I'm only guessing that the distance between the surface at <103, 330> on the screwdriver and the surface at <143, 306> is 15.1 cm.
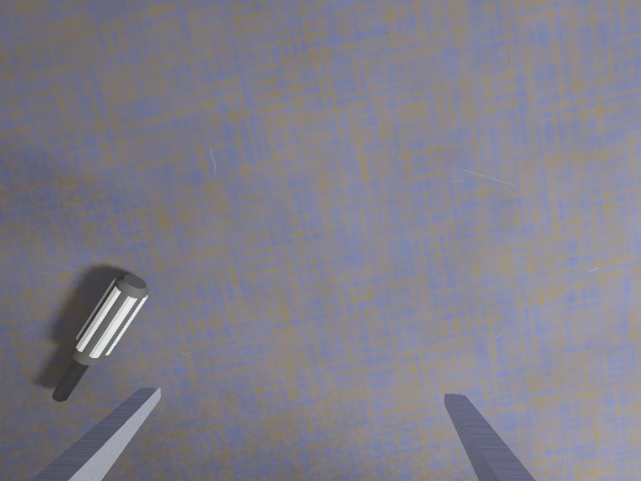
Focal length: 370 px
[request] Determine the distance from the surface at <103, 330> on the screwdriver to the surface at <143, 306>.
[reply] 2.6 cm
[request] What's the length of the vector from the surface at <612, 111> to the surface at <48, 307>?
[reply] 36.4 cm
